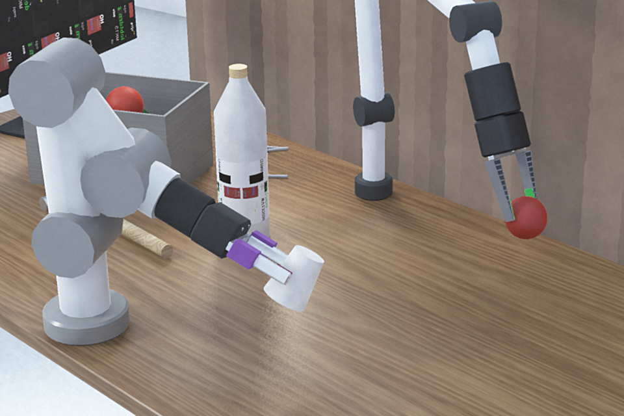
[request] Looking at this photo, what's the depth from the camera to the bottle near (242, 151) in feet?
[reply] Approximately 7.4 ft
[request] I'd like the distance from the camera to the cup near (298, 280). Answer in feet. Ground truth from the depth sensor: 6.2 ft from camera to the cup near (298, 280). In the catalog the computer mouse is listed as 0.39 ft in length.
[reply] 6.2 ft
